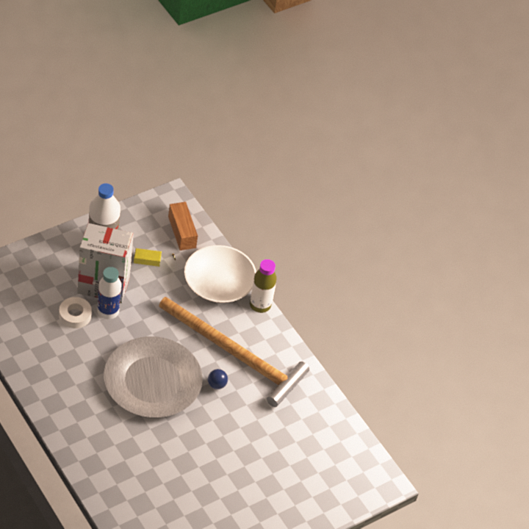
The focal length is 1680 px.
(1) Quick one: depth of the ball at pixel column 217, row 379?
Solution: The camera is 3.25 metres from the ball at pixel column 217, row 379.
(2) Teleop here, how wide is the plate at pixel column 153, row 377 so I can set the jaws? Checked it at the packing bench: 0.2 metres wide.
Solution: 0.2 metres wide.
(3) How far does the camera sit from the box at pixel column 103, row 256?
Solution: It's 3.48 metres away.
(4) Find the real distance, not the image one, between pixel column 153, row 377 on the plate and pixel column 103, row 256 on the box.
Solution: 0.27 metres
